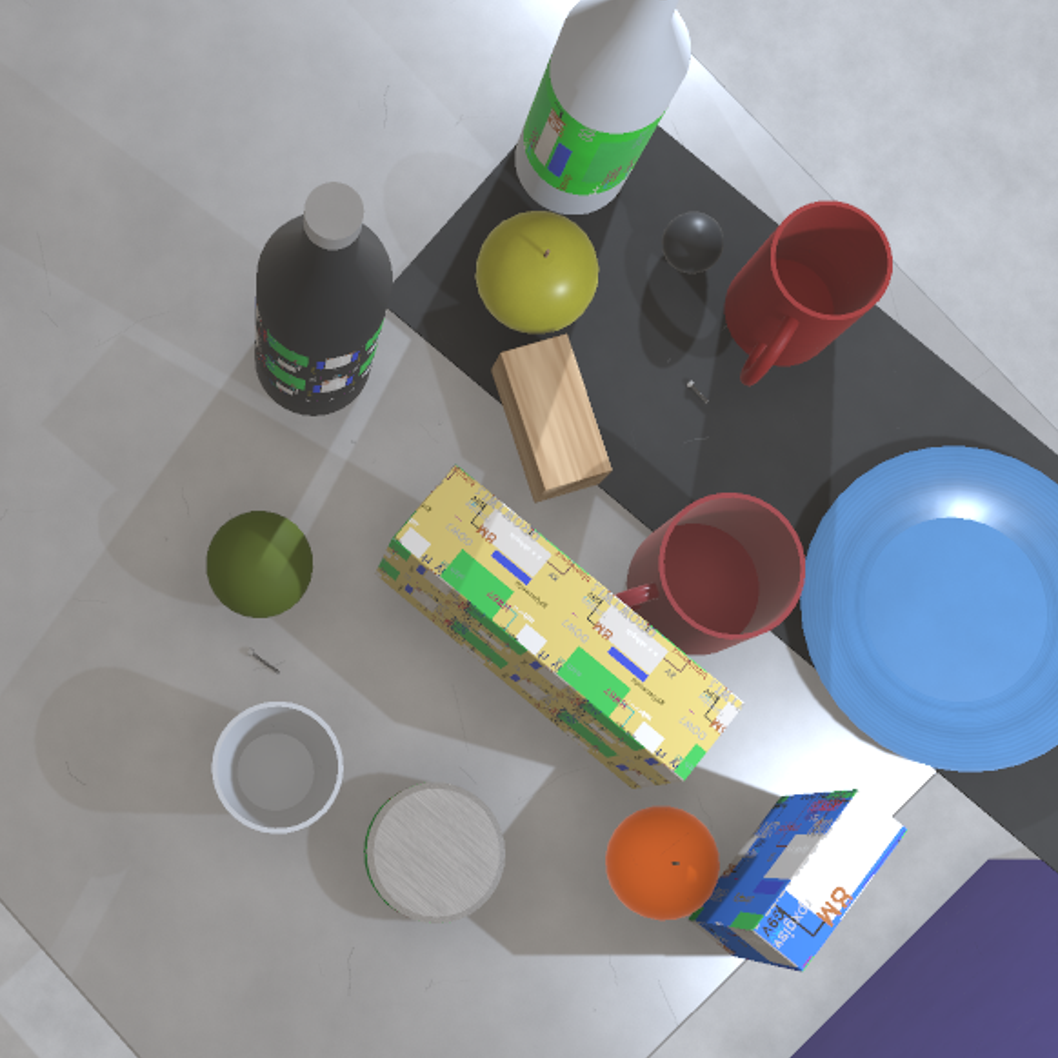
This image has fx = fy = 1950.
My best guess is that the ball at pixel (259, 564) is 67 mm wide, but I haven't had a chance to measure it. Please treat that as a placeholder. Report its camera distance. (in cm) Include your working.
Real size ≈ 6.4 cm
Opposite edges: (206, 564), (311, 564)
Size in pixels = 311 − 206 = 105 px
Distance = focal length × real size ÷ size in pixels = 1950 × 6.4 ÷ 105 = 118.9 cm
